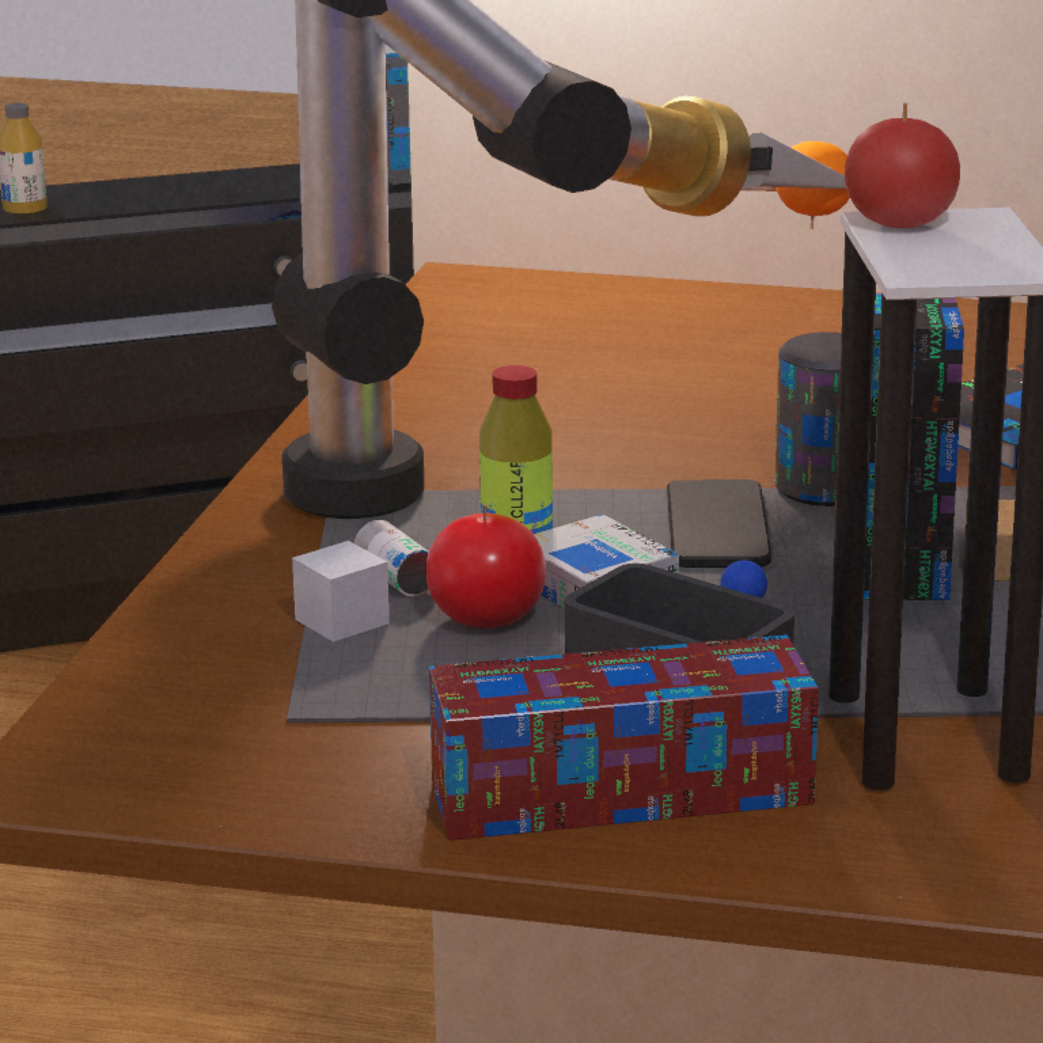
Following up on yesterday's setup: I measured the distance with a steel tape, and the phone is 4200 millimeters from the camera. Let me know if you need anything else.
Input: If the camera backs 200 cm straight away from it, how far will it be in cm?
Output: Going by the figure you gave, it's 620 cm.
